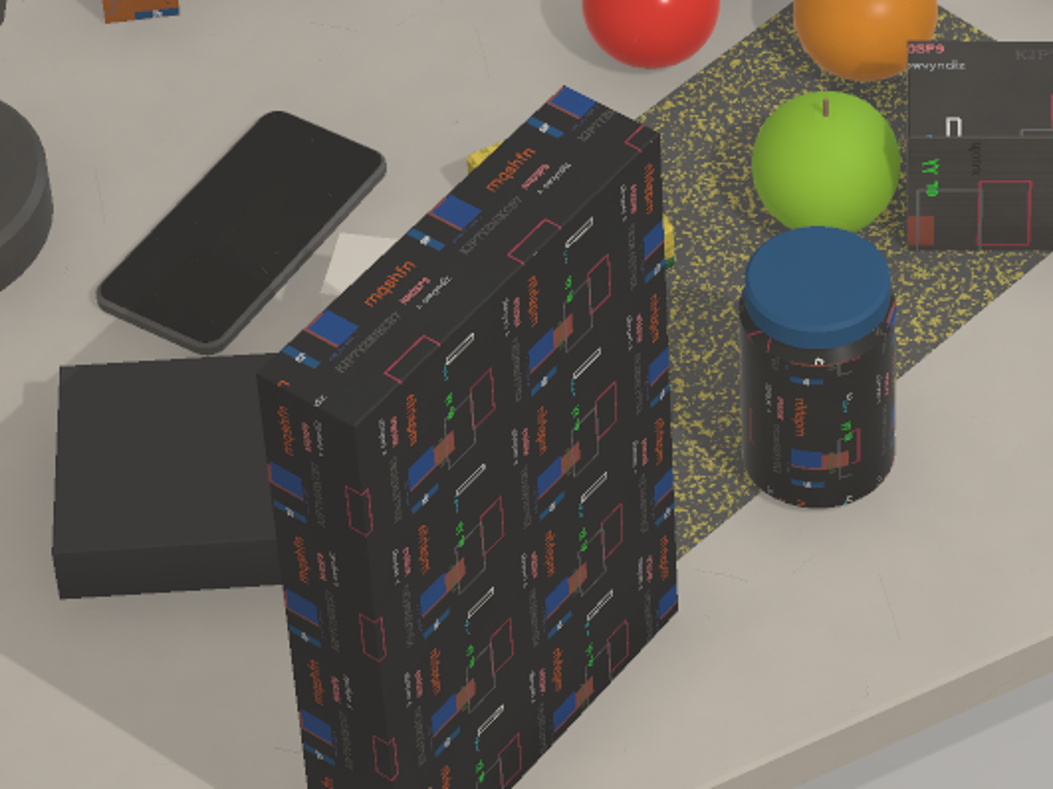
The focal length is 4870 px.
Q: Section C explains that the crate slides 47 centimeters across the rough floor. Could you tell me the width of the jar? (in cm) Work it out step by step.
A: Depth ≈ 214.5 cm
Endpoints: (740, 366), (895, 366)
Span in the image = 895 − 740 = 155 px
Actual span = depth × span in the image ÷ focal length = 214.5 × 155 ÷ 4870 = 6.8 cm
